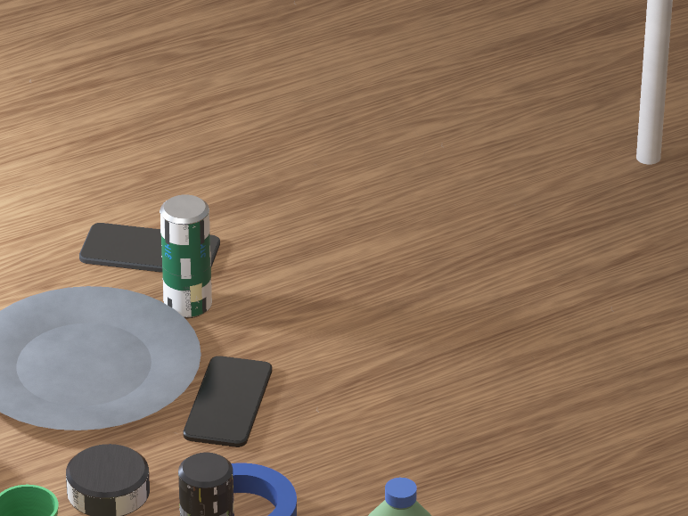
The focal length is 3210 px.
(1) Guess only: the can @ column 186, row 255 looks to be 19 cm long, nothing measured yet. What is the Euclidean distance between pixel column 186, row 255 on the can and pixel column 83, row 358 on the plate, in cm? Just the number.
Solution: 16
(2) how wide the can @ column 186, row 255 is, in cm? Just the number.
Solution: 5
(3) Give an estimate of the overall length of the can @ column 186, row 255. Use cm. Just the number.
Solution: 14
